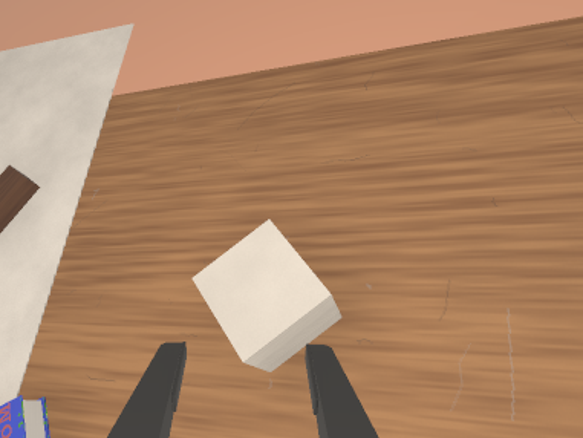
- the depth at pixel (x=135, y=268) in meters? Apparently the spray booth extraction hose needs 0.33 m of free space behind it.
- 0.234 metres
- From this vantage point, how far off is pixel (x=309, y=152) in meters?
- 0.243 metres
